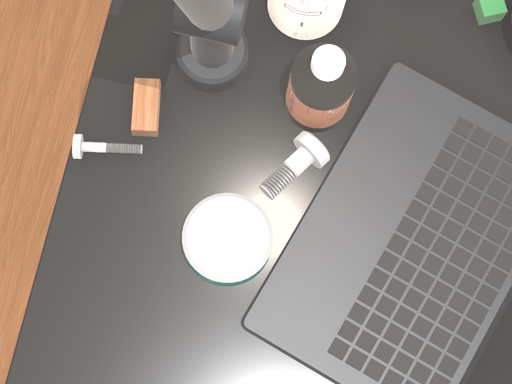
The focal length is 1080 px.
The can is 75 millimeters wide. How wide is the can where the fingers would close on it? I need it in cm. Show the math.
Actual size ~ 7.5 cm (your figure)
Answer: 7.5 cm
